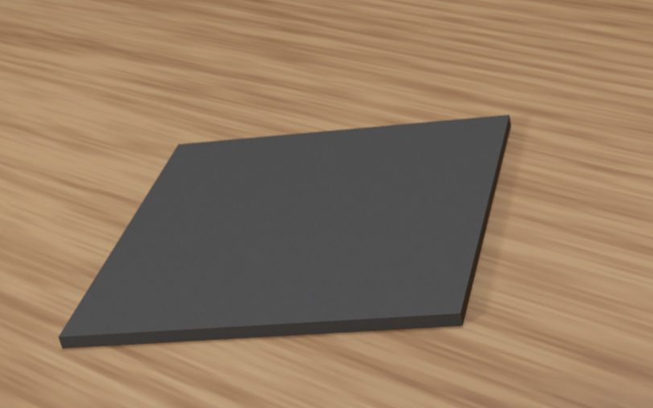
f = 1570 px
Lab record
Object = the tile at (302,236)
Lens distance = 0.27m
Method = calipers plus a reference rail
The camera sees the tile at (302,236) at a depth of 0.27m.
